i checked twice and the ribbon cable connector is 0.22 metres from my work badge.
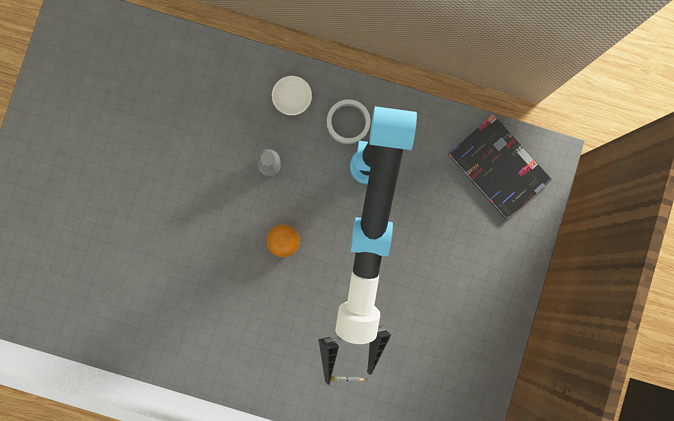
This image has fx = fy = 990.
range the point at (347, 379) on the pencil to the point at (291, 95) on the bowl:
0.69 metres
